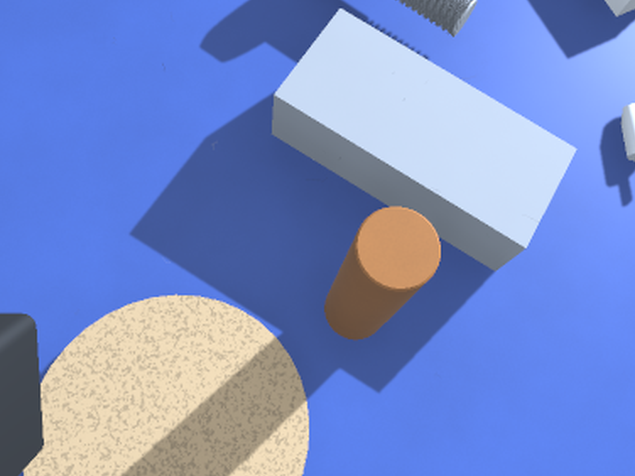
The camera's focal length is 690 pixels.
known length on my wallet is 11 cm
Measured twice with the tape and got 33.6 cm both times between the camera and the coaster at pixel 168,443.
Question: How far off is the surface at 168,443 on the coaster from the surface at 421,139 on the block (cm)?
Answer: 18.9

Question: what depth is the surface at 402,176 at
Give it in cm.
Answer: 34.3

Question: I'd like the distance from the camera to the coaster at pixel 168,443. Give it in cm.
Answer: 33.6

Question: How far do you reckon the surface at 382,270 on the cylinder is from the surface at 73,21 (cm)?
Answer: 26

